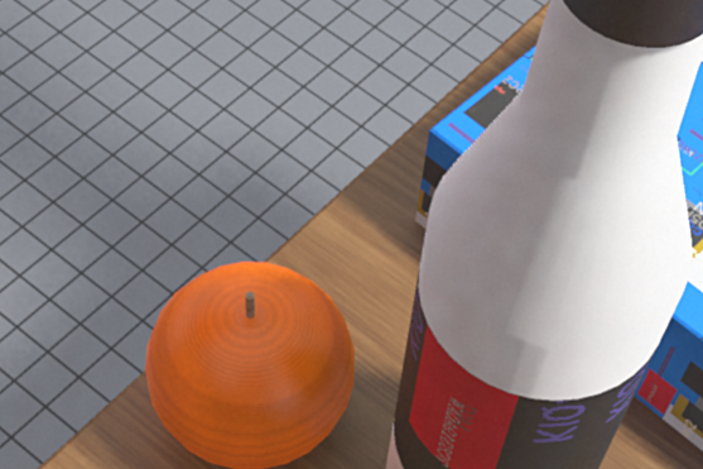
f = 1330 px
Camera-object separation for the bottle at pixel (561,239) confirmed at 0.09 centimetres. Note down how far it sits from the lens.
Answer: Roughly 26.4 centimetres. The 0.09 centimetres figure must have the wrong number or unit.
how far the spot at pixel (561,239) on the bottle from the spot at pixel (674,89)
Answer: Approximately 4.1 centimetres
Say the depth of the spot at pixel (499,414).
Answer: Approximately 30.7 centimetres
